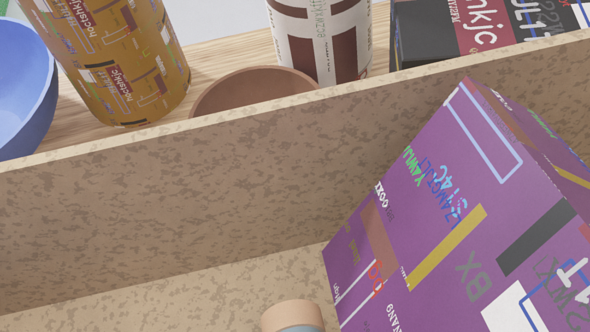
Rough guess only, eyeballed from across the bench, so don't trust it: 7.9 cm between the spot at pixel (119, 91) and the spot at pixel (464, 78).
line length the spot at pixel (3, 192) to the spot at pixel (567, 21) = 26.1 cm
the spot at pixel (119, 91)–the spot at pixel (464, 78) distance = 23.5 cm
